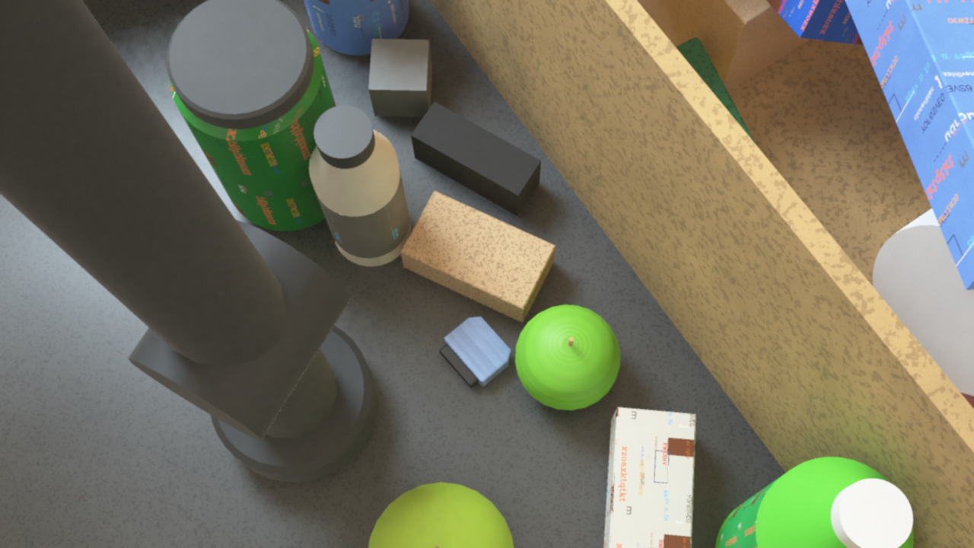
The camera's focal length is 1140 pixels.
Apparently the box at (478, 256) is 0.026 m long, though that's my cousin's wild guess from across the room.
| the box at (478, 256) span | 0.083 m |
